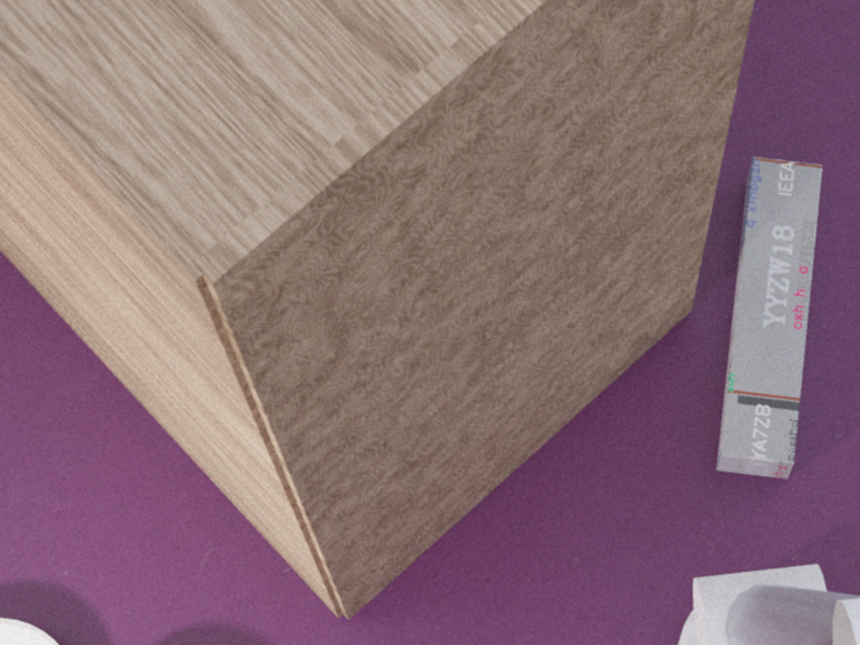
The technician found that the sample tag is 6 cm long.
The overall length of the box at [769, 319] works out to 19 cm.
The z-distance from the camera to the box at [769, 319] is 141 cm.
